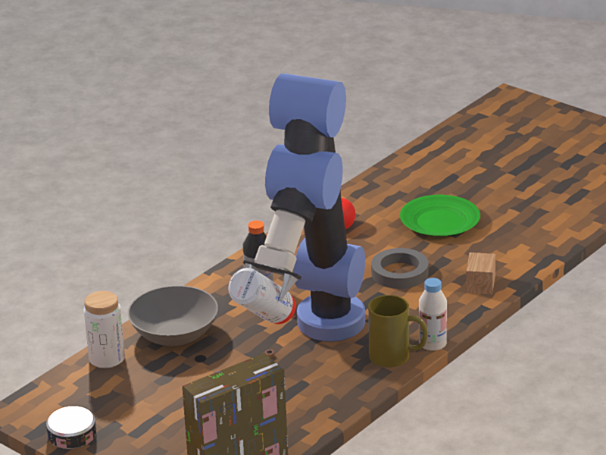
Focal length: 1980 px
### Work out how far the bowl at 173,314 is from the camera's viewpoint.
3.78 m.

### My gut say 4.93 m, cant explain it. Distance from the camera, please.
3.78 m.

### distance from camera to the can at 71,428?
3.44 m.

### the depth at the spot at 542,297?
5.31 m.

